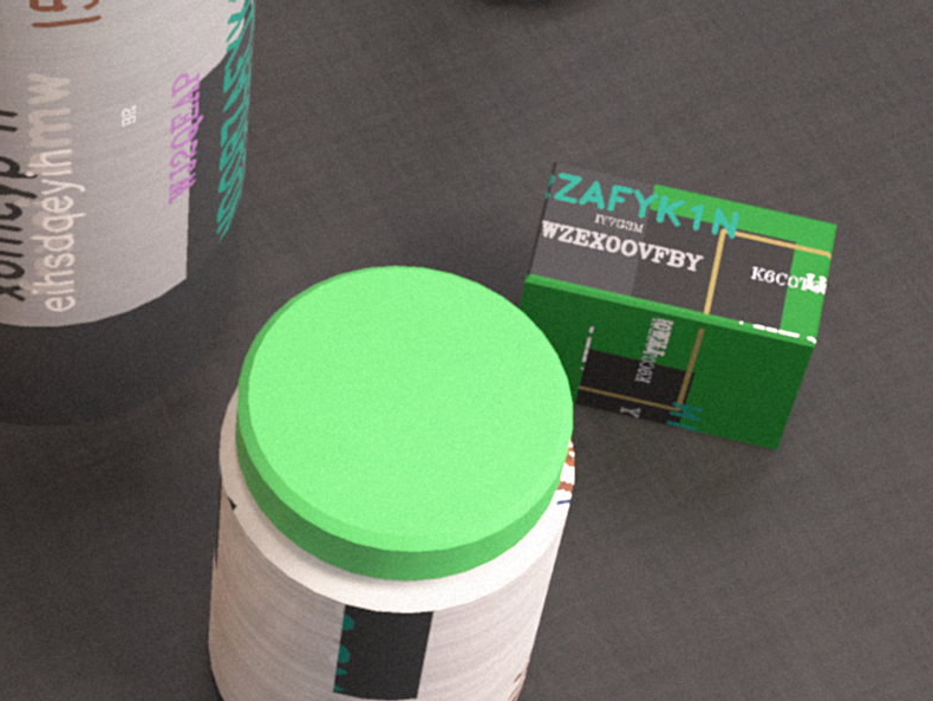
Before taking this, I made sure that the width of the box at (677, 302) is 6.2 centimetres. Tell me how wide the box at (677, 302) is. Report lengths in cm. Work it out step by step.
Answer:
Actual span = 6.2 cm (from the question)
There's nothing to calculate: the width is 6.2 cm.
